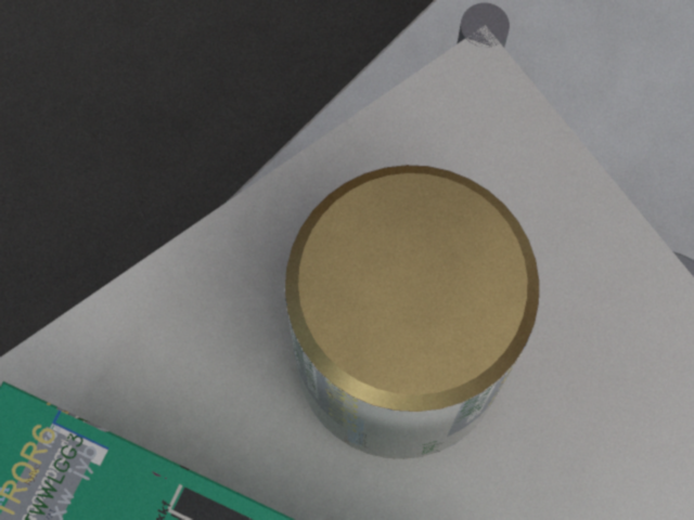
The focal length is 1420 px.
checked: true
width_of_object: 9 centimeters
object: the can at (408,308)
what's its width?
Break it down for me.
Physical span = 9.0 cm (given)
Answer: 9.0 cm
